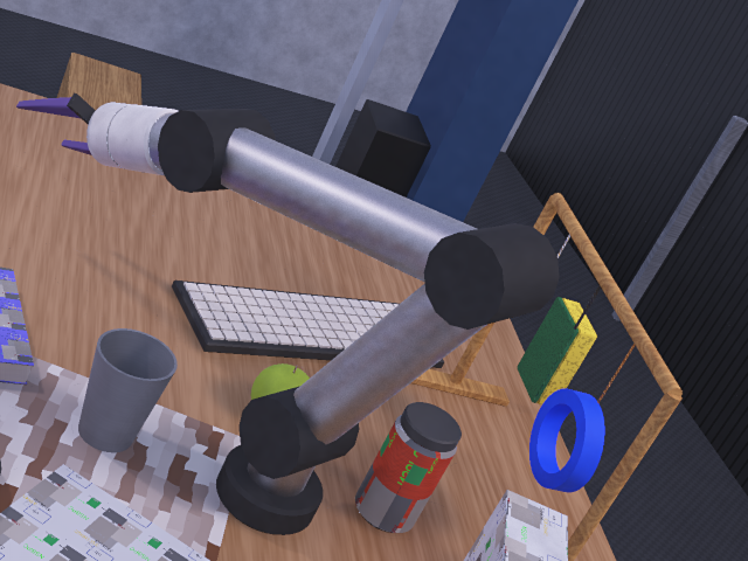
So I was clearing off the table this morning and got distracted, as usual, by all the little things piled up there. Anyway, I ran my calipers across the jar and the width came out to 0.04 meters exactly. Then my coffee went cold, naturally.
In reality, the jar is 0.04 meters wide.
